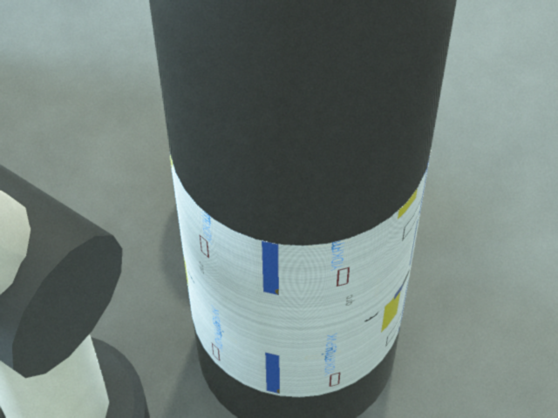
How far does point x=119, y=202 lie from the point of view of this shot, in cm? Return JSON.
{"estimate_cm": 57.4}
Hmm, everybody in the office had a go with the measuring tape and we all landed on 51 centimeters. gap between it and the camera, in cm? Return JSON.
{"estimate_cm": 51}
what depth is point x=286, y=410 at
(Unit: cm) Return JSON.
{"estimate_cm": 43.3}
